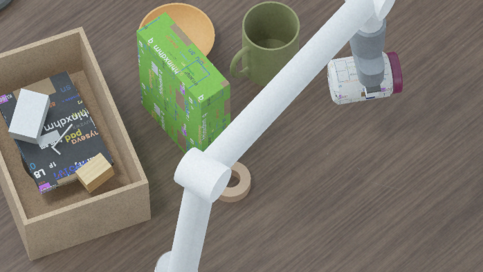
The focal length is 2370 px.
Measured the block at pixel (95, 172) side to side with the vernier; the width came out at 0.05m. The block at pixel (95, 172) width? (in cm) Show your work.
Actual size = 5.0 cm (as stated)
No estimate is needed, so the answer is 5.0 cm.
